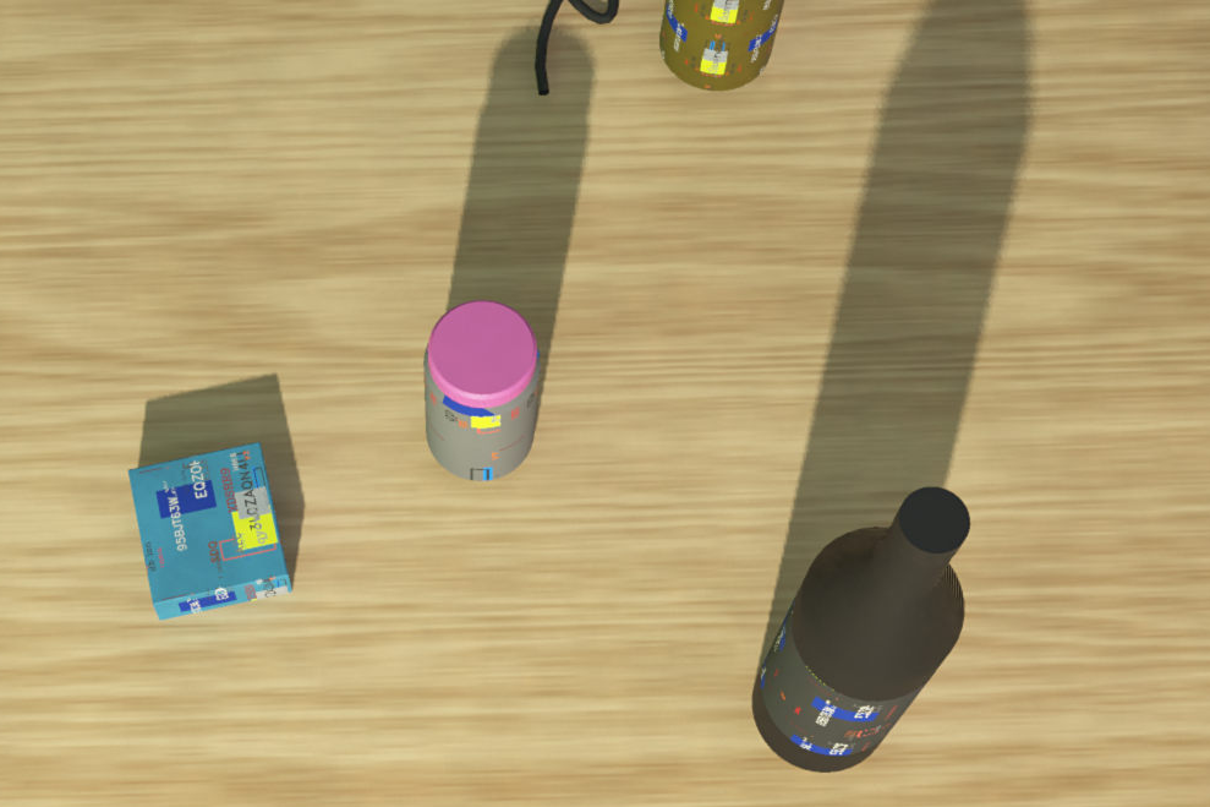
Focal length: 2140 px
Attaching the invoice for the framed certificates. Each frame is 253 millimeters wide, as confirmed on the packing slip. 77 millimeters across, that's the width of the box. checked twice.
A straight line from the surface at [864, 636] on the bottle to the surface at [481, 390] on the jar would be 258 millimeters long.
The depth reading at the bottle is 1002 millimeters.
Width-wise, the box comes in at 77 millimeters.
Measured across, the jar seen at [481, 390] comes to 61 millimeters.
